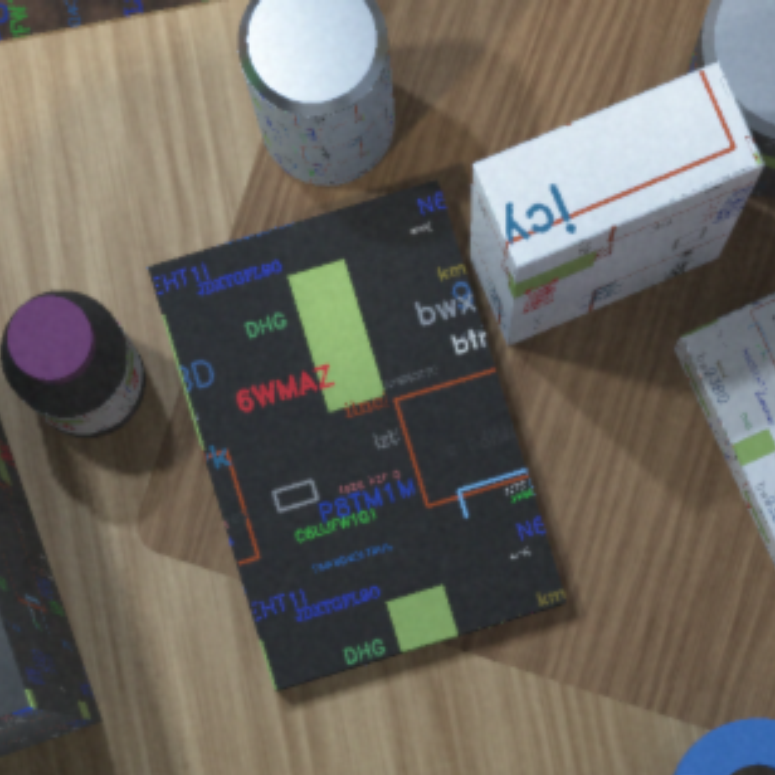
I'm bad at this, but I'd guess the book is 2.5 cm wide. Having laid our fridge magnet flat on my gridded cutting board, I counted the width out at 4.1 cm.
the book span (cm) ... 17.1
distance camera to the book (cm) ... 119.2
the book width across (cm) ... 11.7
